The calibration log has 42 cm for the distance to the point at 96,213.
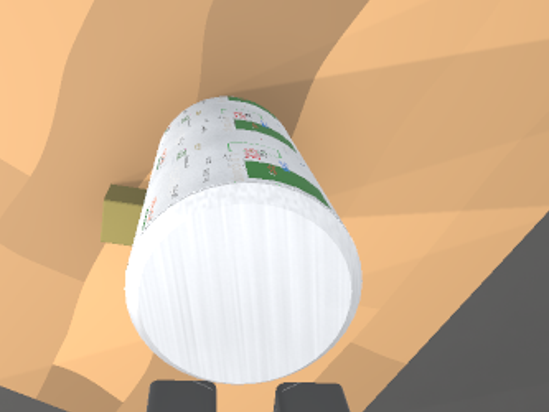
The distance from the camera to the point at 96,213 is 42 cm.
